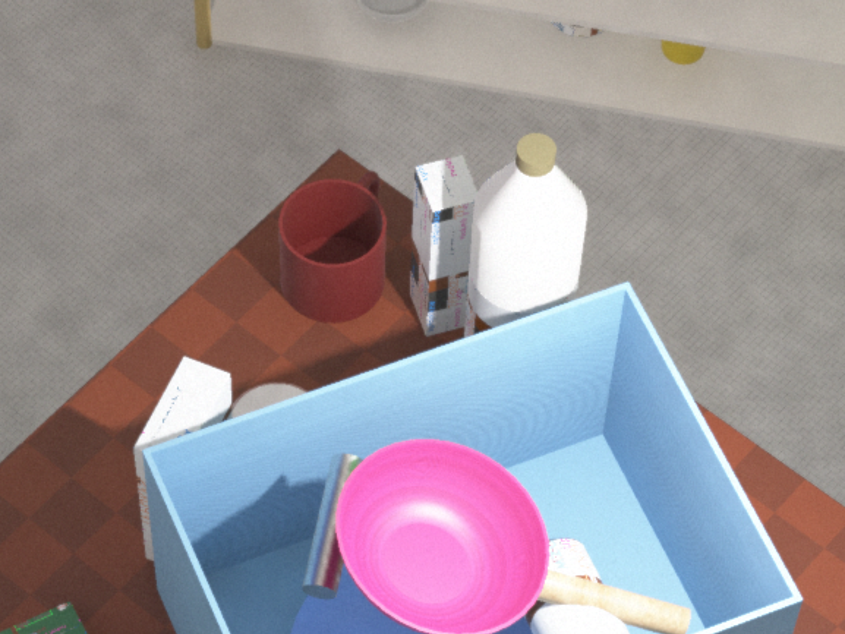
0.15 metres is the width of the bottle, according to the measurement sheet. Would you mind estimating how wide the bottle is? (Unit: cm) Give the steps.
True size ≈ 15.0 cm, as given
So the width is 15.0 cm.
